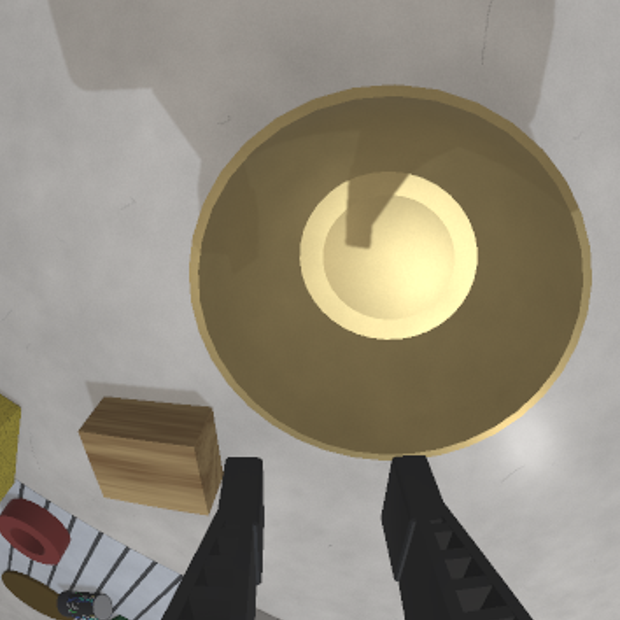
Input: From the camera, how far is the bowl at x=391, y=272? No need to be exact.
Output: 0.17 m
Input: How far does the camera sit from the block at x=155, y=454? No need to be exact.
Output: 0.19 m
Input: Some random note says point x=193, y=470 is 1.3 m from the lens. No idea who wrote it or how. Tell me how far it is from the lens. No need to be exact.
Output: 0.19 m
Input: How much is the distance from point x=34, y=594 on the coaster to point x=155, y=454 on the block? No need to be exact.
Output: 0.35 m
